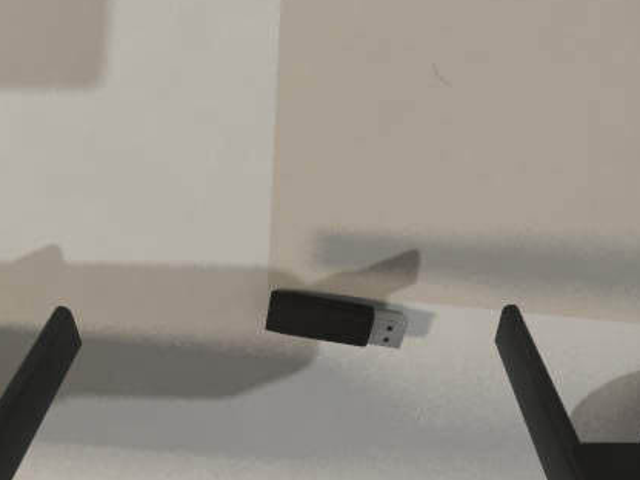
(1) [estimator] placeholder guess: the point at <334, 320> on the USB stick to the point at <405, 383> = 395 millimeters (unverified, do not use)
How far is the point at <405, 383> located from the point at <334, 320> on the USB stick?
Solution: ~48 millimeters
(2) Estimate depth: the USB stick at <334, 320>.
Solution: 176 millimeters or so.
